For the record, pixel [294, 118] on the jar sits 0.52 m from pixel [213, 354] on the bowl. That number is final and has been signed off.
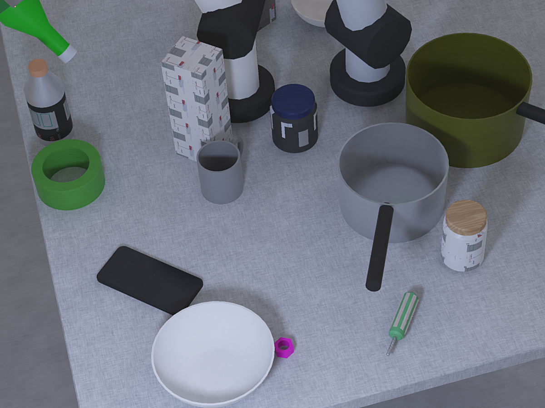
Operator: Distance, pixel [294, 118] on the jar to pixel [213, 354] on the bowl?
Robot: 0.52 m
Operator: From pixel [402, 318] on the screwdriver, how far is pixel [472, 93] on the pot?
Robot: 0.62 m
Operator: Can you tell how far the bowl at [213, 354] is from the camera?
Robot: 2.27 m
